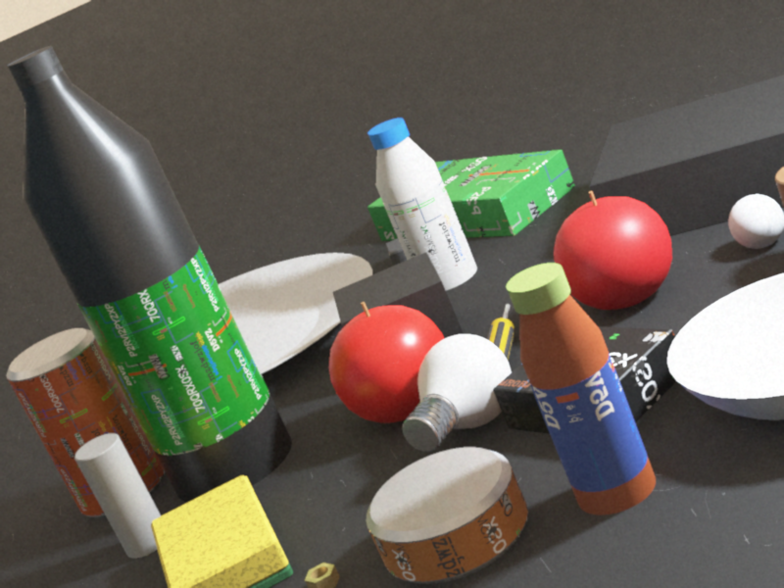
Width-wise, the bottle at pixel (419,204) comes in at 4.9 centimeters.
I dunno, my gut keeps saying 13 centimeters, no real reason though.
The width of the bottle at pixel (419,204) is 4.9 centimeters.
